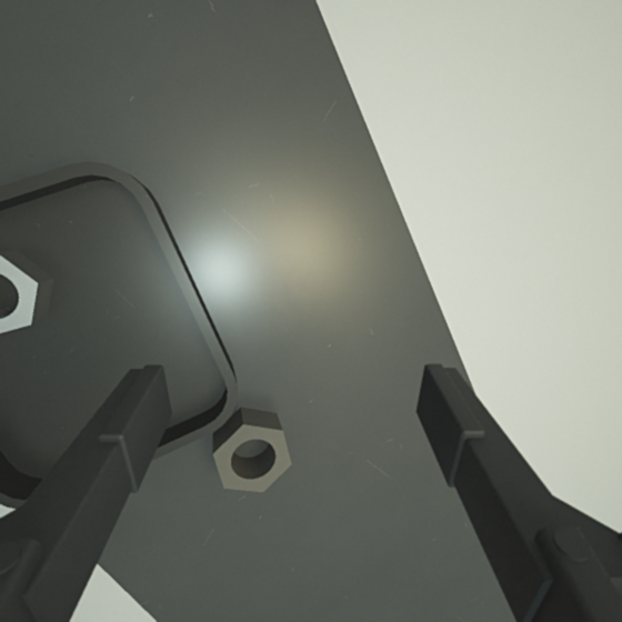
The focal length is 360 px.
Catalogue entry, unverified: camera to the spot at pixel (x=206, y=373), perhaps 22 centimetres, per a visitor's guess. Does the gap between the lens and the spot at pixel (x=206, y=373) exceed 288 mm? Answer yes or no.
No
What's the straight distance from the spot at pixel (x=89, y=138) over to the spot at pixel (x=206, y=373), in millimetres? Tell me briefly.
About 126 mm.
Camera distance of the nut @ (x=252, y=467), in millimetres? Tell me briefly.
211 mm from the camera.
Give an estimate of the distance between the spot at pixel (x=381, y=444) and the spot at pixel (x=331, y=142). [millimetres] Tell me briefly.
Estimated: 190 mm.
